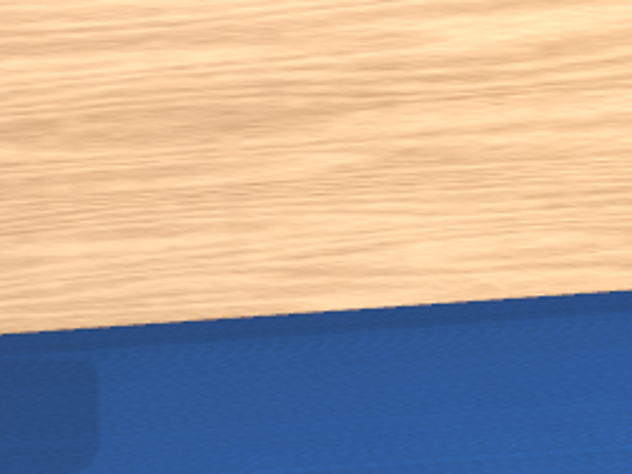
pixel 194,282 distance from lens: 16.2 inches
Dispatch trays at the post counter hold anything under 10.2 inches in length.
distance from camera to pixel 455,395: 34.7 inches
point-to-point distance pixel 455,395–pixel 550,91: 20.8 inches
